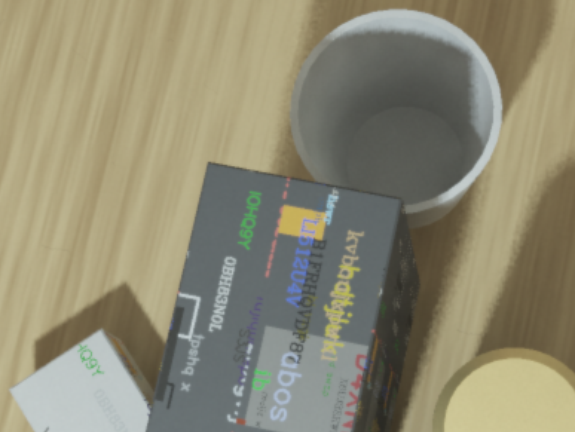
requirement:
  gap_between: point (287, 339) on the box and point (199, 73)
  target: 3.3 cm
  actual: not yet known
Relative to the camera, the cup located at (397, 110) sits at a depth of 66.5 cm.
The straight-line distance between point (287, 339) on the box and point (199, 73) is 21.8 cm.
